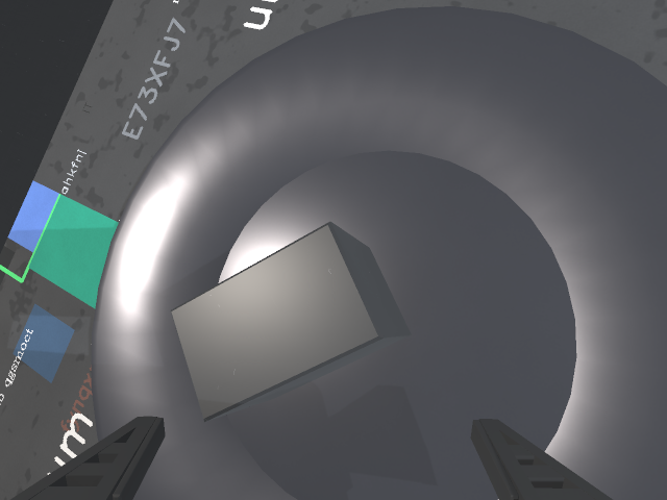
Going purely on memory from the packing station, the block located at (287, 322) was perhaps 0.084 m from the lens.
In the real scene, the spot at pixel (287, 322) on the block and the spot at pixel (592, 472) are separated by 0.093 m, point to point.
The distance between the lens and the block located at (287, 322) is 0.111 m.
